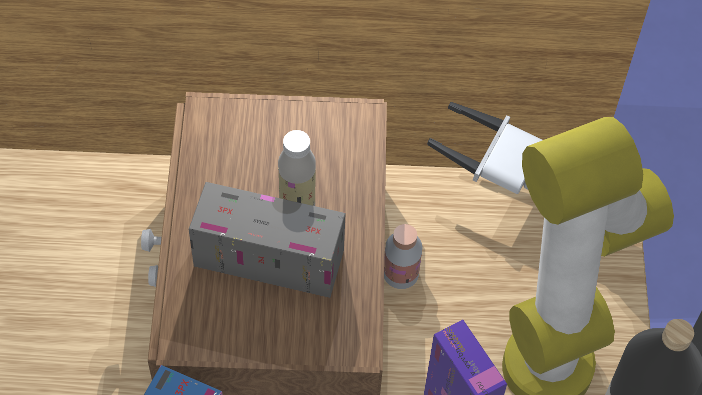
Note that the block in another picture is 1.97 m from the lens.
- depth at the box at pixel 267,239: 1.55 m.
